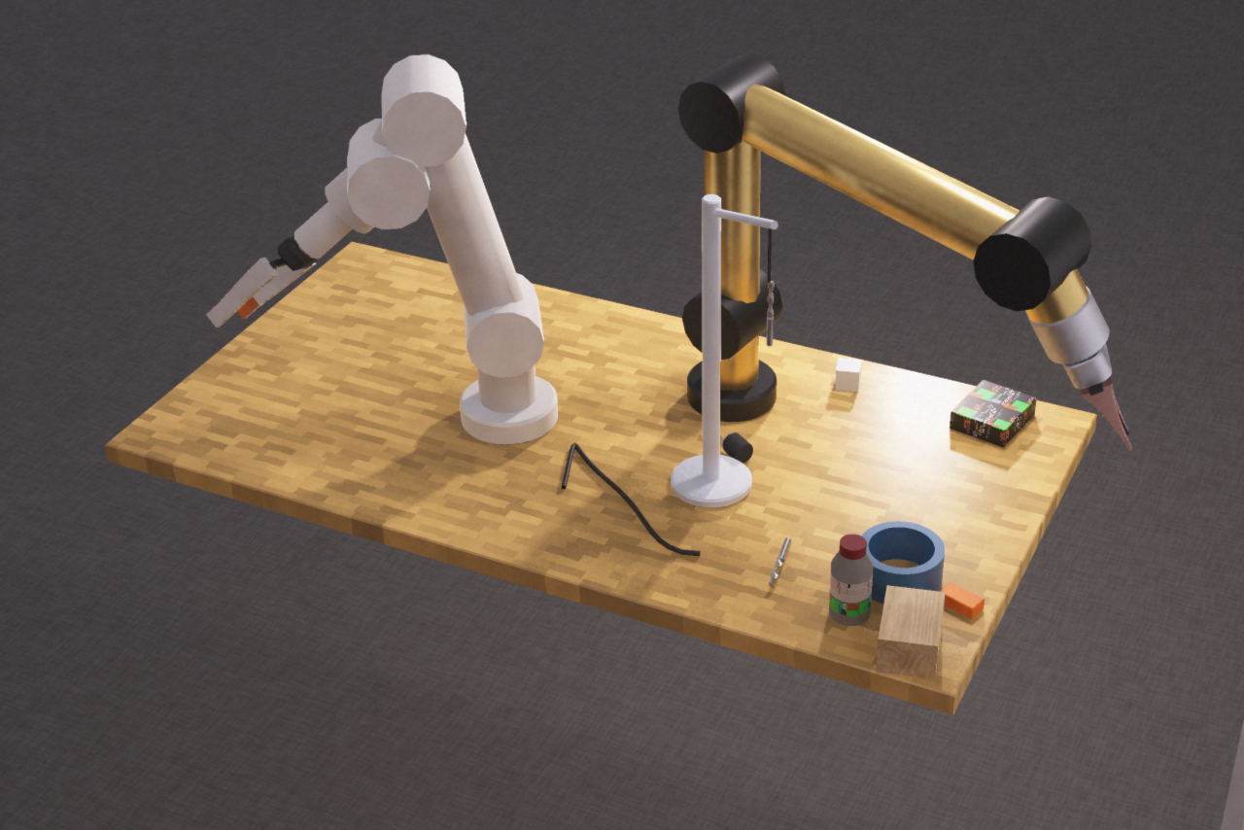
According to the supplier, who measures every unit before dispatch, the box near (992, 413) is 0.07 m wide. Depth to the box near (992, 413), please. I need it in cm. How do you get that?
Real size = 7.0 cm, as given
Edge pixels: (960, 402), (1024, 424)
Apparent size = √((1024 − 960)² + (424 − 402)²) = 68 px
Focal length ≈ 1920 px
Distance = focal length × real size / apparent size = 1920 × 7.0 / 68 = 197.6 cm
